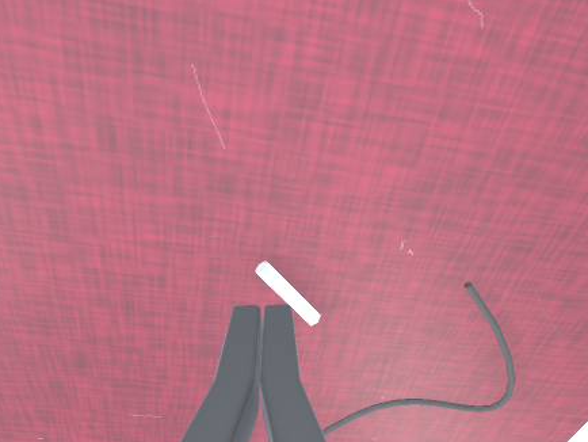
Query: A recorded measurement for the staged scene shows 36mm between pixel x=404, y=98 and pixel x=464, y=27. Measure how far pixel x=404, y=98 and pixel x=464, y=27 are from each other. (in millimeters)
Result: 36
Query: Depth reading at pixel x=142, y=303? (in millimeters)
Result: 265
